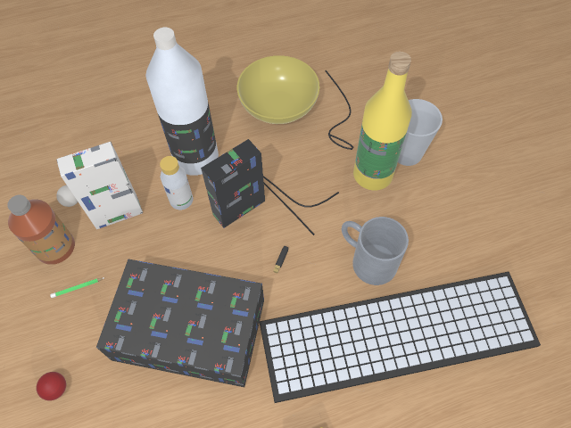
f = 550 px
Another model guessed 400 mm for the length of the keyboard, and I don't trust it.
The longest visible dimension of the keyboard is 433 mm.
